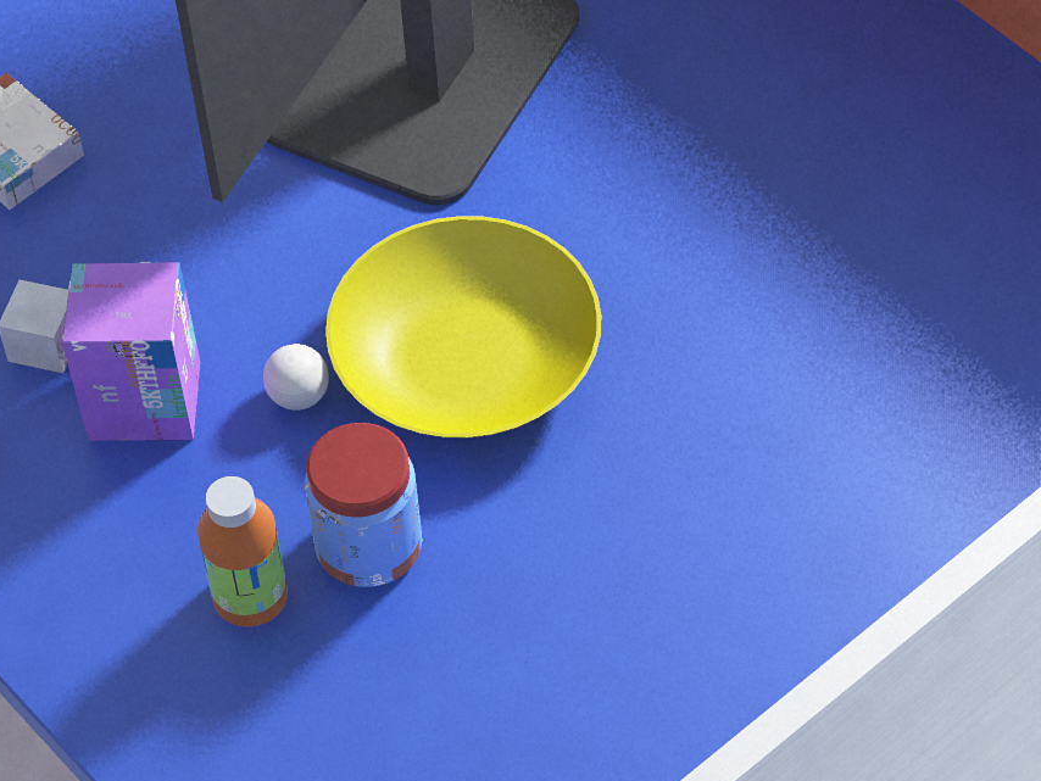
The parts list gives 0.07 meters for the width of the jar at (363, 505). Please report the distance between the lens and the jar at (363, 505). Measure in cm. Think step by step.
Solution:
True span ≈ 7.0 cm (given)
Opposite edges: (309, 511), (418, 497)
Span in pixels = sqrt((418 - 309)^2 + (511 - 497)^2) = 110 px
Focal length ≈ 3060 px
Depth = focal length * true span / span in pixels = 3060 * 7.0 / 110 = 194.7 cm
